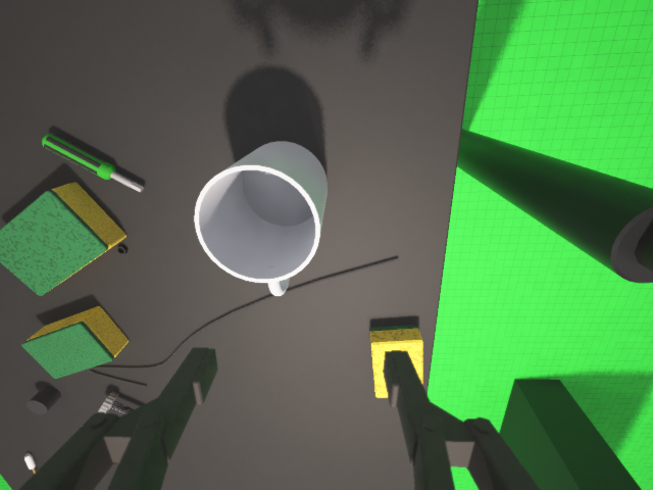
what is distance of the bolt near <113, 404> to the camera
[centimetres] 46.4 cm
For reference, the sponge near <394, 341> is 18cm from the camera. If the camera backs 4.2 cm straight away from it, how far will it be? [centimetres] 22.2 cm
